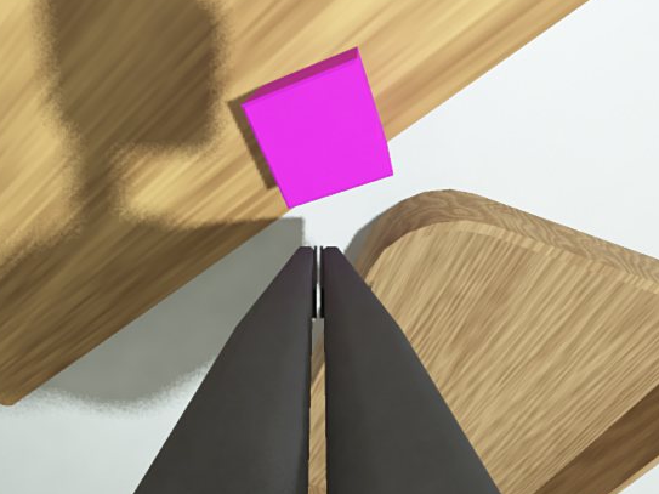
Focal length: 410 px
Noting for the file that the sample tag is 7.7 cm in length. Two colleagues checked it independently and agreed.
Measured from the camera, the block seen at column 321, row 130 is 12.2 cm away.
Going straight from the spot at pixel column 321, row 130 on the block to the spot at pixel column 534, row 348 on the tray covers 15.7 cm.
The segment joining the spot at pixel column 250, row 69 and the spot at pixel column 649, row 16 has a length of 13.3 cm.
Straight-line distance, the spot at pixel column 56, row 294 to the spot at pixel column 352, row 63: 19.2 cm.
